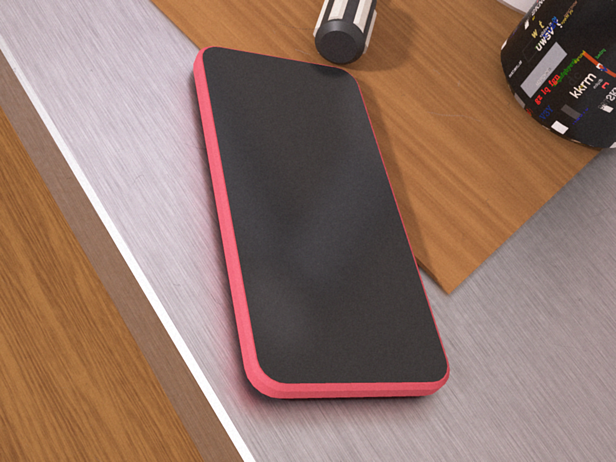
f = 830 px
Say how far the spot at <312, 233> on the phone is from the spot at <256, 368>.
around 6.3 cm
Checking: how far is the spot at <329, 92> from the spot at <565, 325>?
around 14 cm
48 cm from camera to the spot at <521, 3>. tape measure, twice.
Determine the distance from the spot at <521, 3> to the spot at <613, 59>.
around 11.1 cm
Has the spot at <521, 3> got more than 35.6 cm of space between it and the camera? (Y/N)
Y
